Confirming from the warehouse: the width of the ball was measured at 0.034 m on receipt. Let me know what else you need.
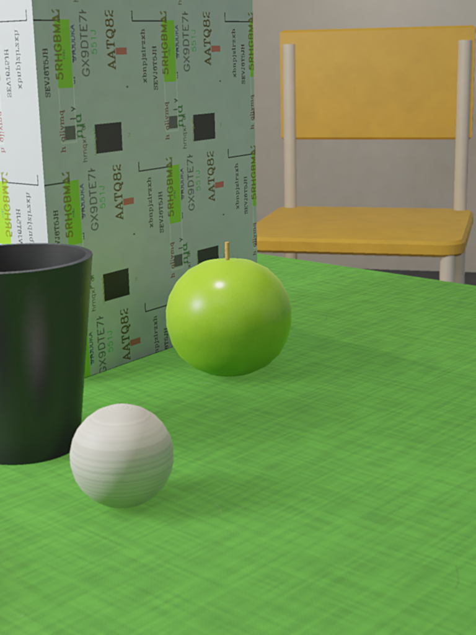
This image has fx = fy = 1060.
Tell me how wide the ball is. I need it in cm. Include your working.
Real size ≈ 3.4 cm (given)
No estimate is needed, so the answer is 3.4 cm.
